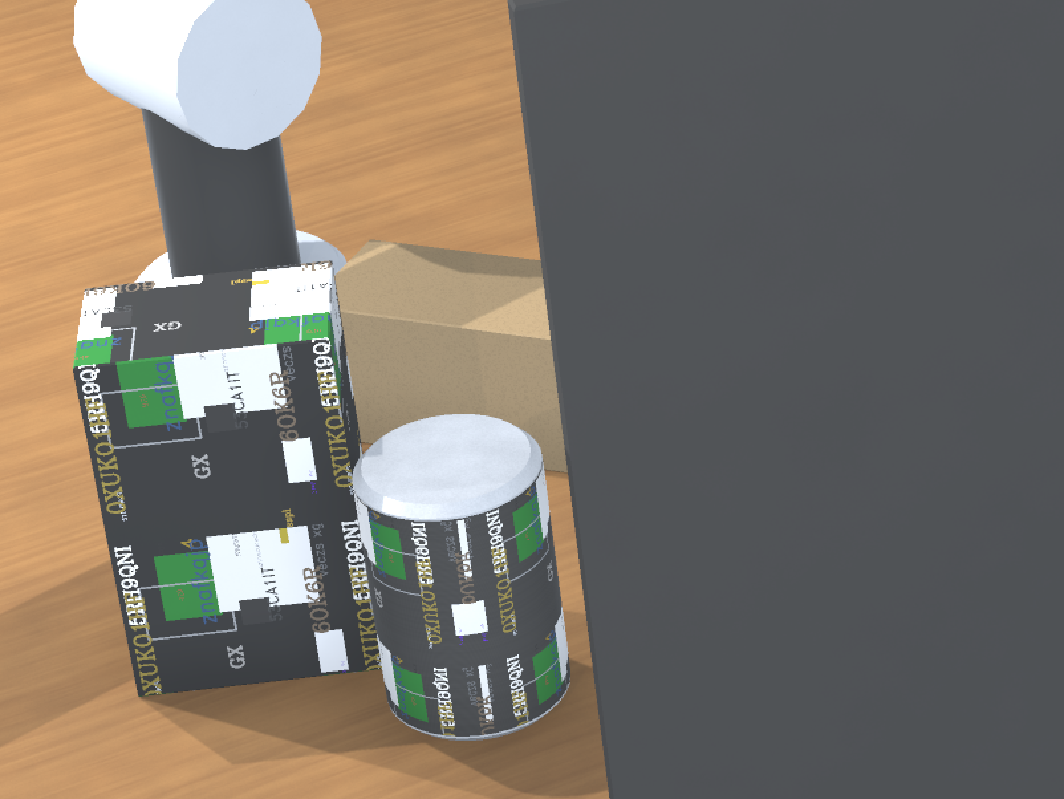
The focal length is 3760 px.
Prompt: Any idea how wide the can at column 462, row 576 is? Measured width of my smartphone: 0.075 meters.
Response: The can at column 462, row 576 measures 0.07 meters across.

